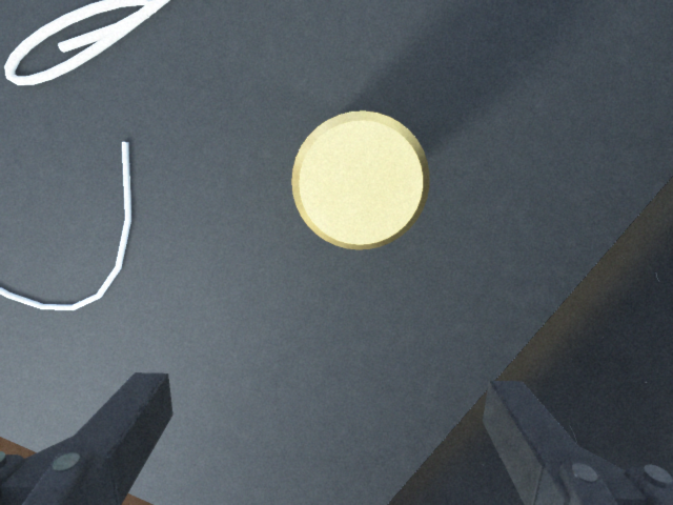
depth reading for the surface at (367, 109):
290 mm
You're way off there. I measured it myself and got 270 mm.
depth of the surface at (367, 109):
270 mm
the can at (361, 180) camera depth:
172 mm
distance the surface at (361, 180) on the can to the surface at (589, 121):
195 mm
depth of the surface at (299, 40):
258 mm
